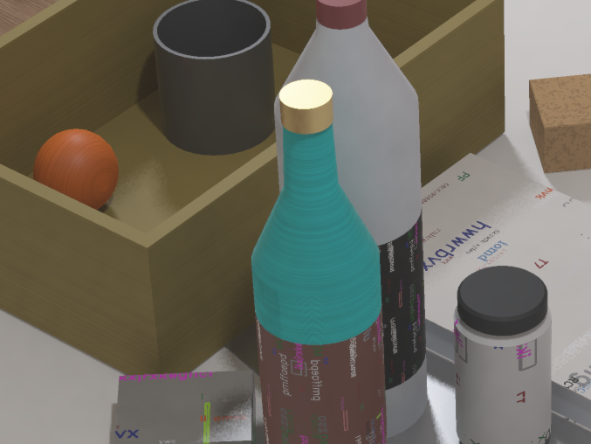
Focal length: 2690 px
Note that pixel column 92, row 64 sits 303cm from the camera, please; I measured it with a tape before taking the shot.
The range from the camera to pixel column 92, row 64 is 303cm.
